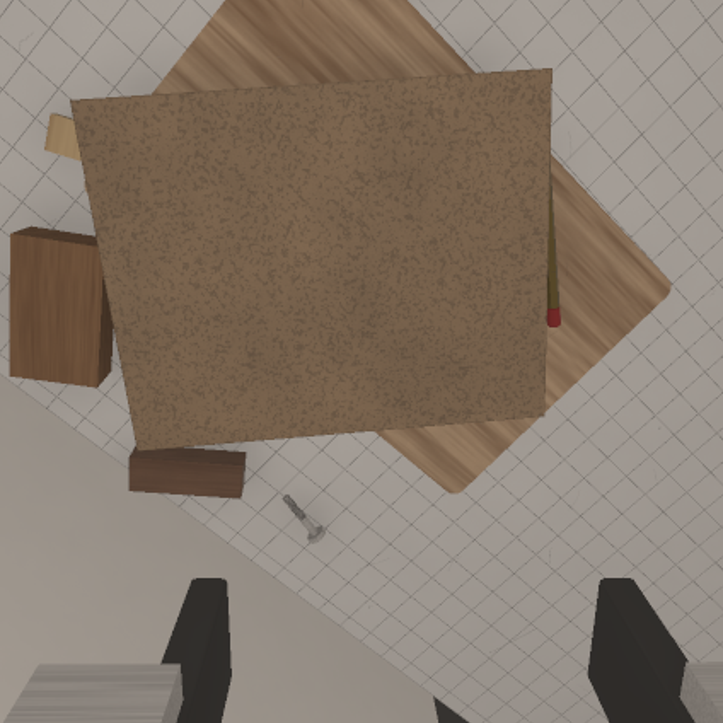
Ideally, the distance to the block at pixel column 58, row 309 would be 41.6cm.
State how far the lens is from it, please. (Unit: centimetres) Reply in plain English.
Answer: 43.8cm.
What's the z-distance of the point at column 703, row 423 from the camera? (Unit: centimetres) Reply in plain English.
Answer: It's 52.4cm away.
